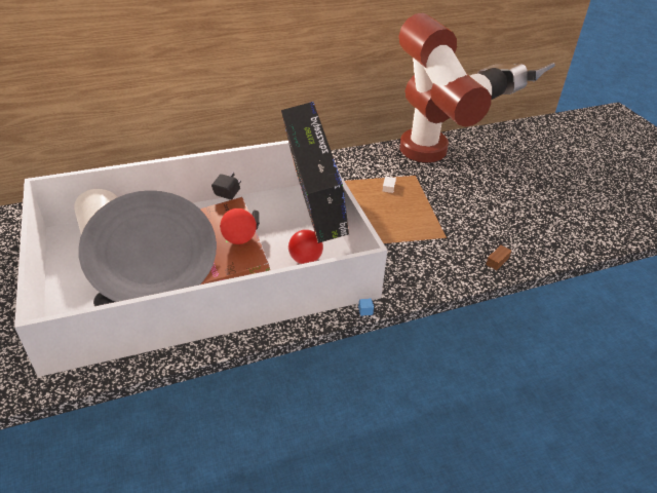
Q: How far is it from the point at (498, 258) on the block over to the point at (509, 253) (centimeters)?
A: 3.6
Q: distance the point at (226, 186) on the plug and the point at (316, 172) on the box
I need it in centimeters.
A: 23.7
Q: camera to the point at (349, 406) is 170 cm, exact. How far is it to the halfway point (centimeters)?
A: 85
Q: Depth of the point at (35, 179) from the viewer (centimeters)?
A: 113.1
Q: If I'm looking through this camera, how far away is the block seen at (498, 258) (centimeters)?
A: 115.2
